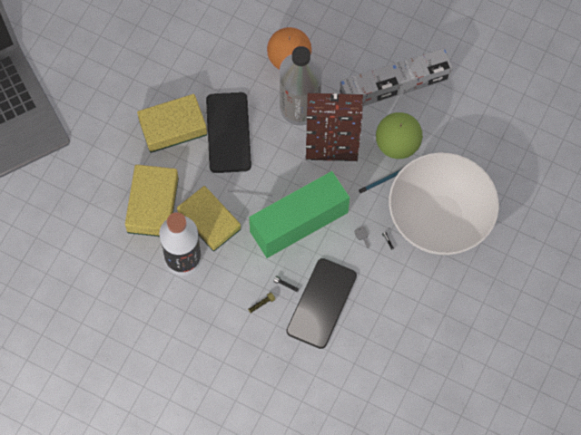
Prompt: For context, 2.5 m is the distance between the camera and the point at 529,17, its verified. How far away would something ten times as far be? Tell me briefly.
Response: It works out to 25 m.

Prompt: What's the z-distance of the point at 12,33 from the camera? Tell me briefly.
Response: The point at 12,33 is at a depth of 2.44 m.

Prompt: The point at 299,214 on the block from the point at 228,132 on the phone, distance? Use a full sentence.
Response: The segment joining the point at 299,214 on the block and the point at 228,132 on the phone has a length of 0.21 m.

